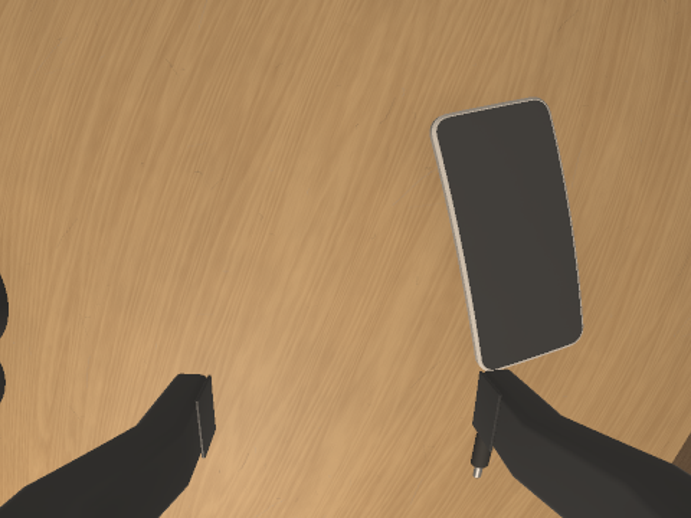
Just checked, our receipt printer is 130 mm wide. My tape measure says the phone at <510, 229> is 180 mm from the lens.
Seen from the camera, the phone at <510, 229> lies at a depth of 180 mm.
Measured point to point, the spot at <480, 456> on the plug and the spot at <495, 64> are 175 mm apart.
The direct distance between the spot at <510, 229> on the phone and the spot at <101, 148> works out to 173 mm.
